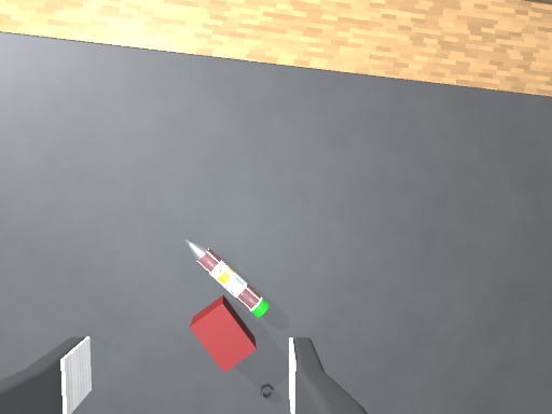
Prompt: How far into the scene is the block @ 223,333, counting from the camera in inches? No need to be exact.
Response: 13

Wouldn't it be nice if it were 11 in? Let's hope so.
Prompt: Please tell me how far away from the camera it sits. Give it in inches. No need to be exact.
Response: 13

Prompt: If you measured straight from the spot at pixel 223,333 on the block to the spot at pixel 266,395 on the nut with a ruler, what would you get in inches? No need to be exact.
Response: 4

